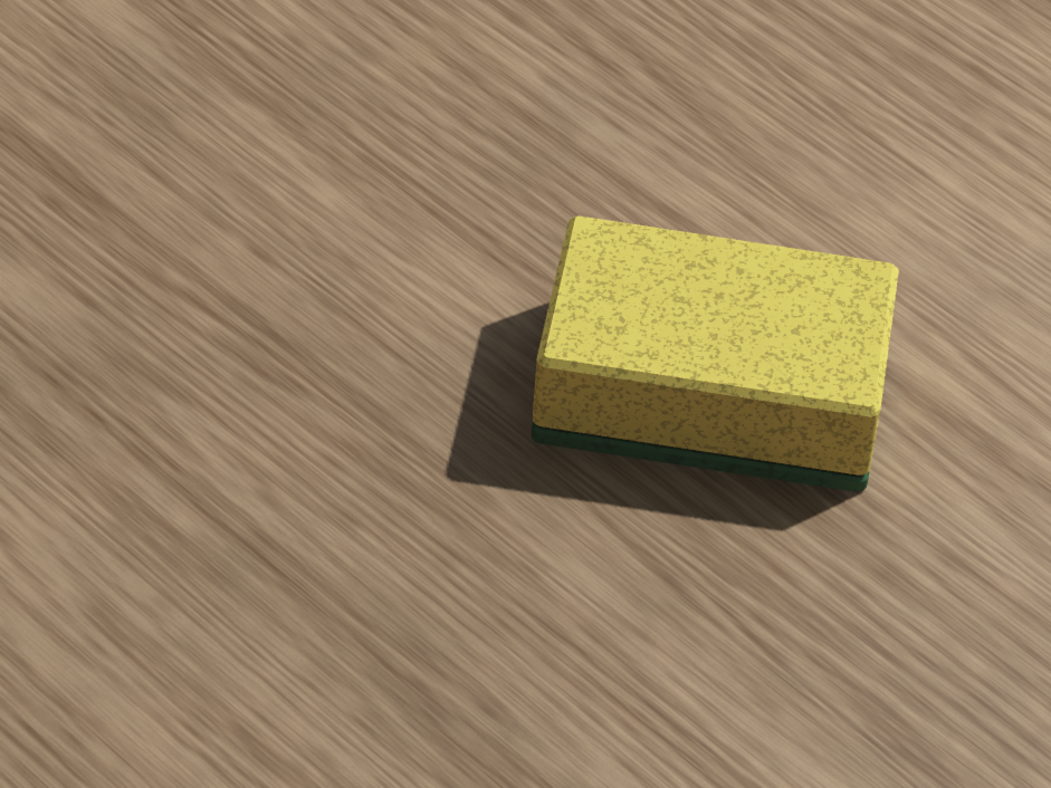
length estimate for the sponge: 9.5 centimeters
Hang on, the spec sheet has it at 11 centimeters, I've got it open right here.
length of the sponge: 11 centimeters
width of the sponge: 7.8 centimeters
